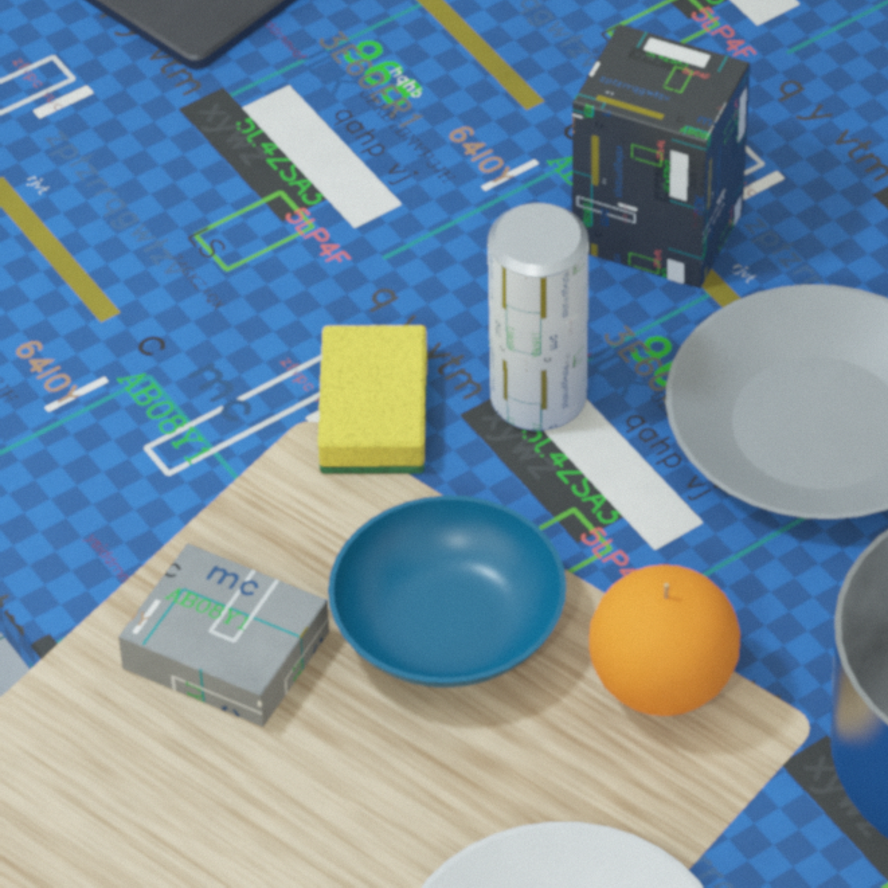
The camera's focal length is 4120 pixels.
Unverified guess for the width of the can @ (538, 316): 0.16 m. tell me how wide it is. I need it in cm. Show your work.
Depth: about 221.6 cm
Edge pixels: (489, 317), (586, 317)
Apparent size = 586 - 489 = 97 px
Physical size = depth * apparent size / focal length = 221.6 * 97 / 4120 = 5.2 cm
